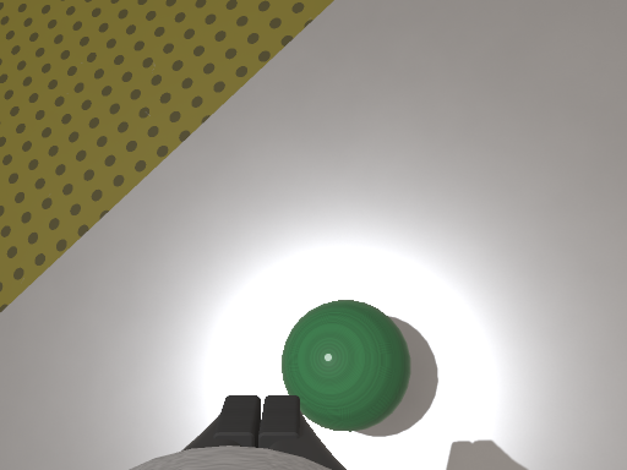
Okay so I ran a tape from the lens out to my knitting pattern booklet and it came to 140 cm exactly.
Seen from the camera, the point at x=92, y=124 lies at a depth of 38.6 cm.
